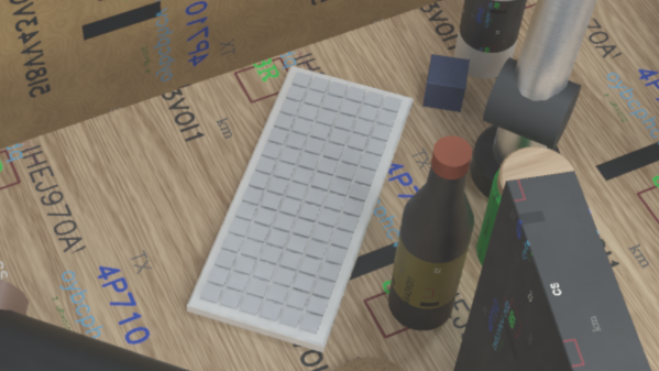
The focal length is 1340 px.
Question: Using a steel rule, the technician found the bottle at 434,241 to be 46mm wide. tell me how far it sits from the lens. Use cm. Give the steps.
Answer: Actual size ≈ 4.6 cm (as stated)
Opposite edges: (401, 227), (470, 239)
Size in pixels = sqrt((470 - 401)^2 + (239 - 227)^2) = 70 px
Depth = focal length * actual size / size in pixels = 1340 * 4.6 / 70 = 88.1 cm
